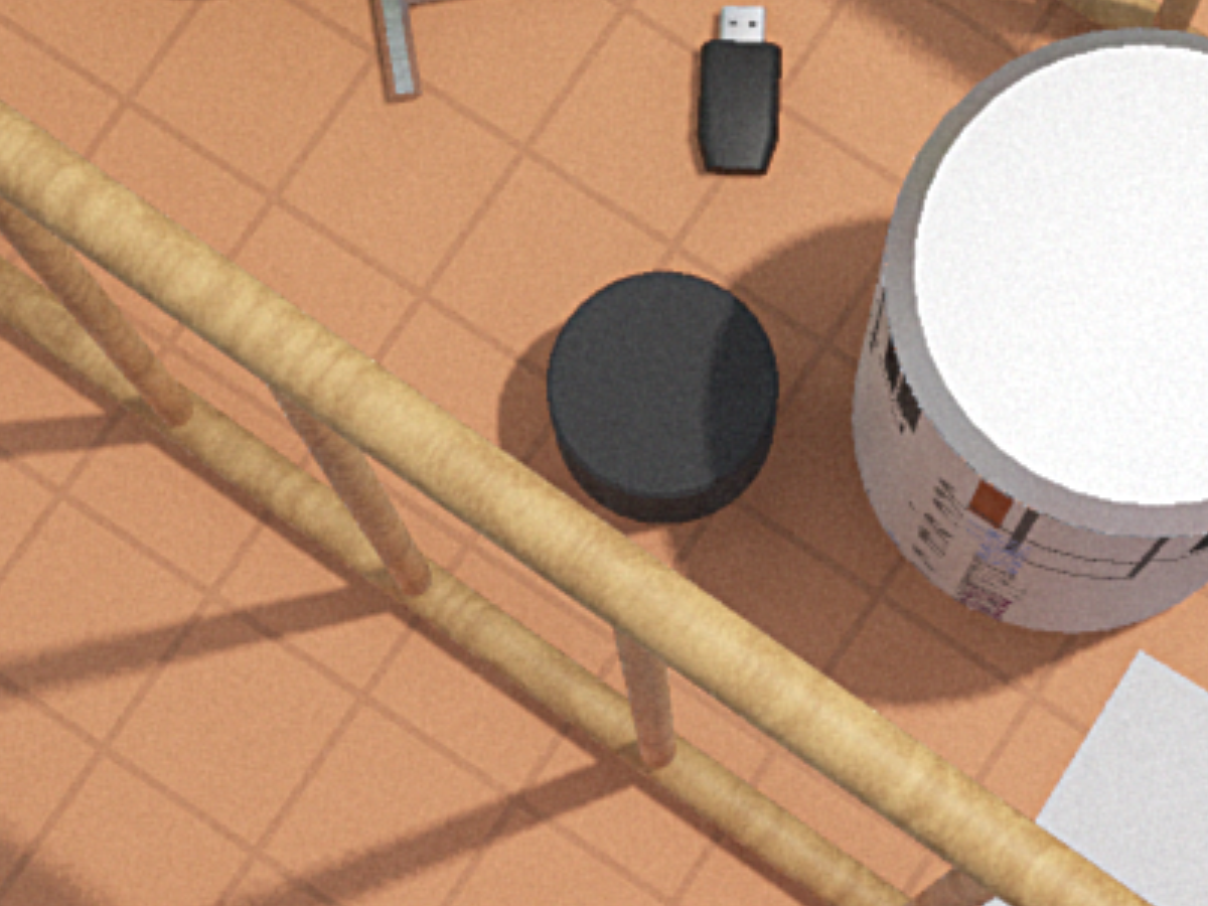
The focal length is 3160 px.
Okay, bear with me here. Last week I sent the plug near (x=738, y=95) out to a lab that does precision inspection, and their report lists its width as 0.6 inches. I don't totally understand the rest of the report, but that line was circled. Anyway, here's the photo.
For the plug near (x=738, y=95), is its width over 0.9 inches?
no

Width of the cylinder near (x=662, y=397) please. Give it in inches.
1.6

